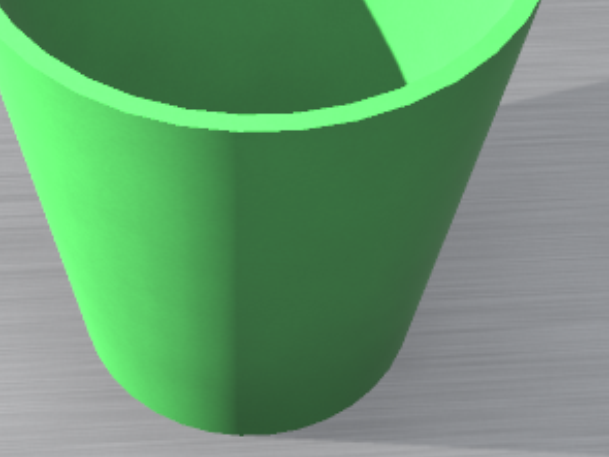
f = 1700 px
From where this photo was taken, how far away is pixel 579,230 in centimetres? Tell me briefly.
Somewhere near 34.2 cm.
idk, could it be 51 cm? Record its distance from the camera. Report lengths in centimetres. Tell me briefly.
Looks like 34.2 cm.
